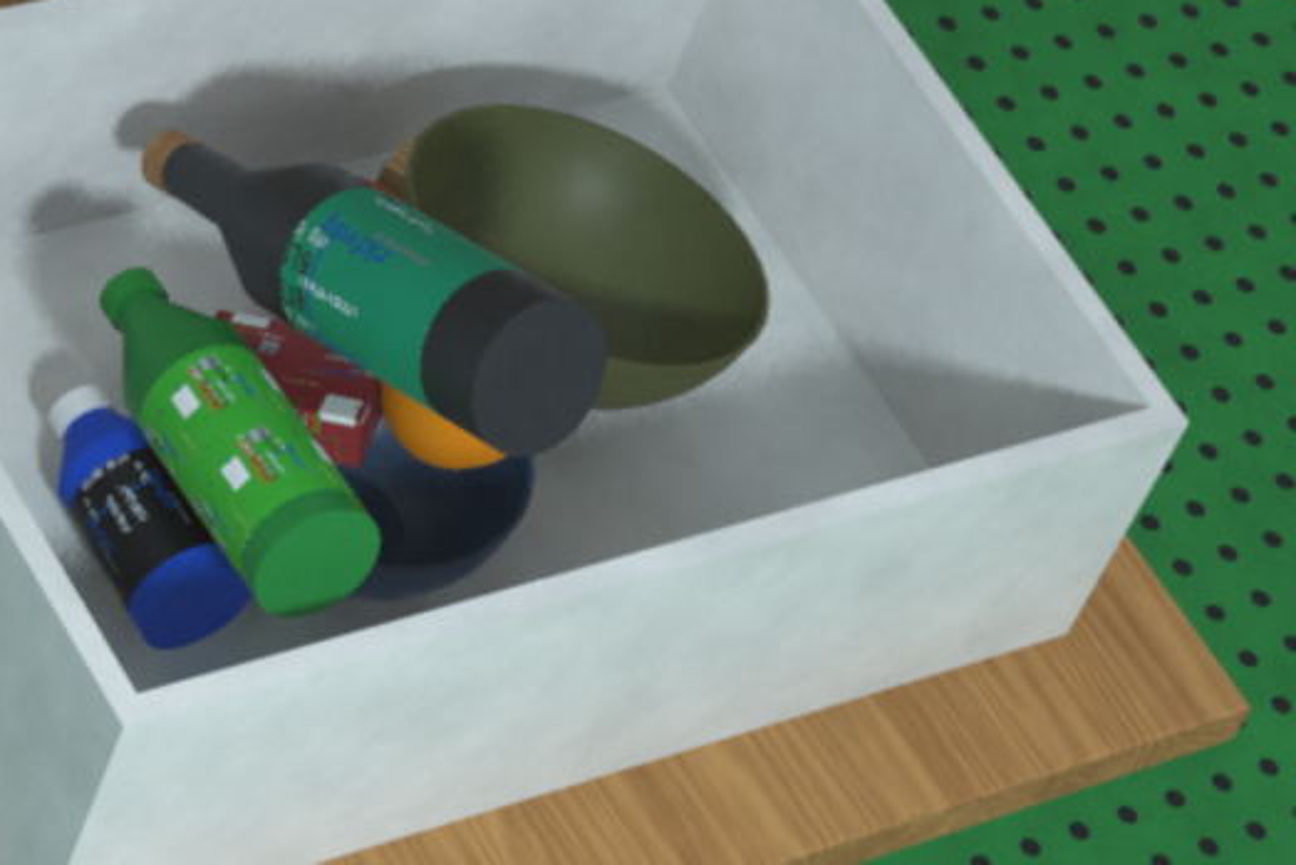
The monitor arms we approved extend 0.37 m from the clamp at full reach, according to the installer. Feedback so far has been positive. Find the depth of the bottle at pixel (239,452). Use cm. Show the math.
Actual size ≈ 6.0 cm
Edge pixels: (175, 474), (282, 399)
Size in pixels = √((282 − 175)² + (474 − 399)²) = 131 px
Focal length ≈ 5880 px
Distance = focal length × actual size / size in pixels = 5880 × 6.0 / 131 = 269.3 cm
